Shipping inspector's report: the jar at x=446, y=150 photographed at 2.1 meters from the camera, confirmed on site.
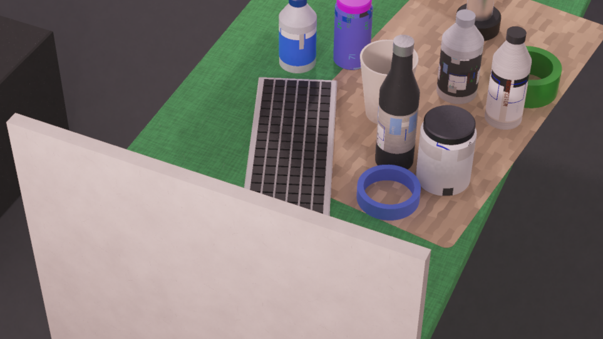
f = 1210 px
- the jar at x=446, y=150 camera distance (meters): 2.1
